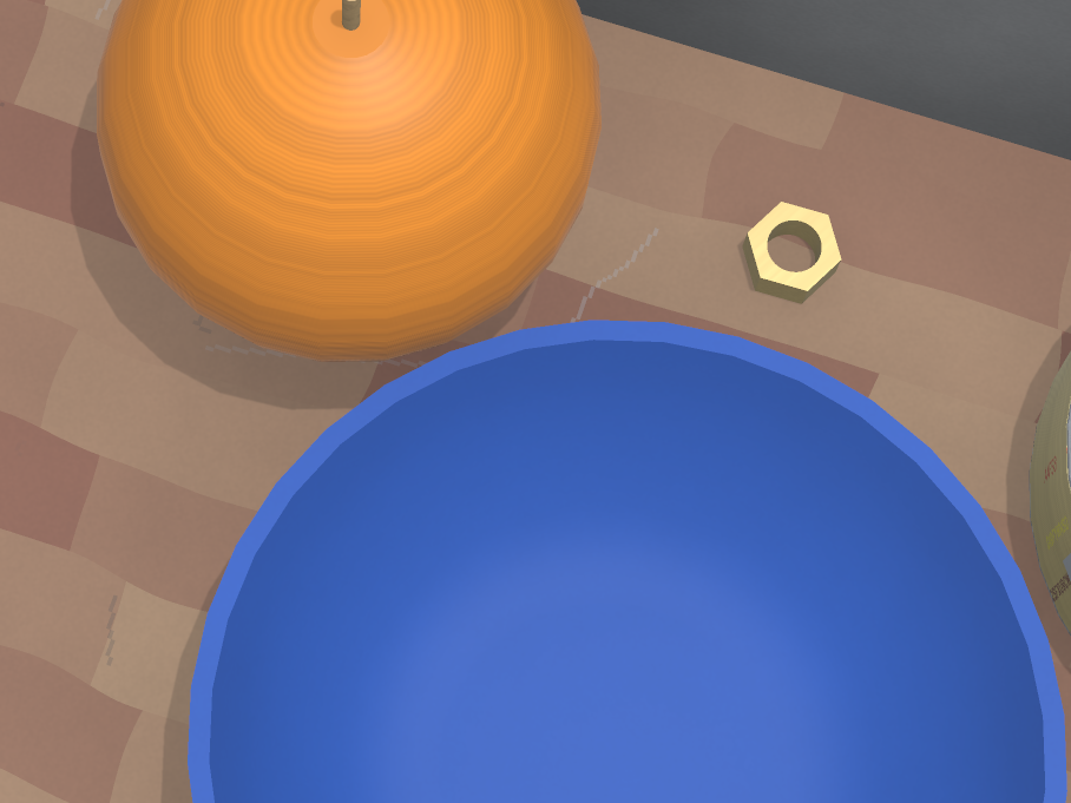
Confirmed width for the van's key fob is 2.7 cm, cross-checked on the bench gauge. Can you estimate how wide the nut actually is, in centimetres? About 1.5 cm
